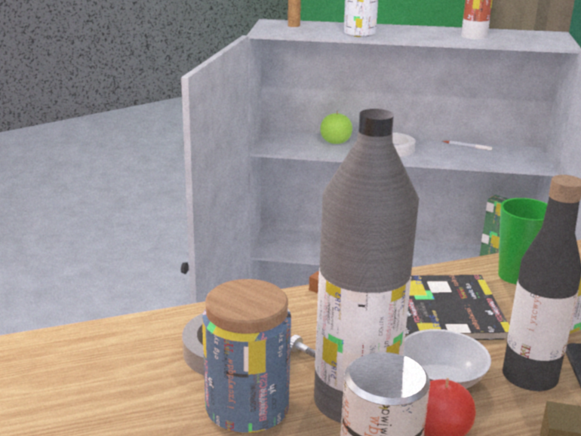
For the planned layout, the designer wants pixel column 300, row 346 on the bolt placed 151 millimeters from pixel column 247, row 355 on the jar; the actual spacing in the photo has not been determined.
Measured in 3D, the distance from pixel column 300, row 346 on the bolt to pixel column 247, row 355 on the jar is 172 millimeters.
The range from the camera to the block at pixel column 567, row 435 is 747 millimeters.
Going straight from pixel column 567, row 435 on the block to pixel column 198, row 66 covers 1119 millimeters.
